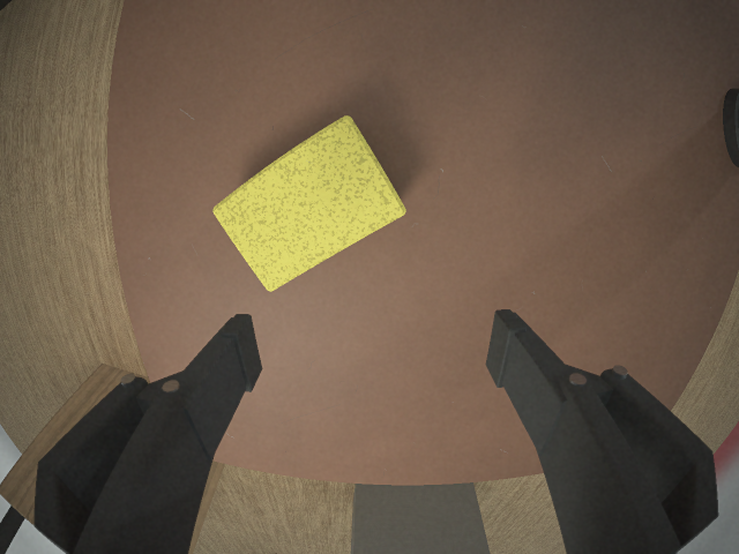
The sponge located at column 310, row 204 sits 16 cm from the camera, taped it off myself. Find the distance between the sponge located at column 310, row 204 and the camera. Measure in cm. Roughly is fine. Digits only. 16
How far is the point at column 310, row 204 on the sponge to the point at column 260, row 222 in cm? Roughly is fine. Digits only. 3
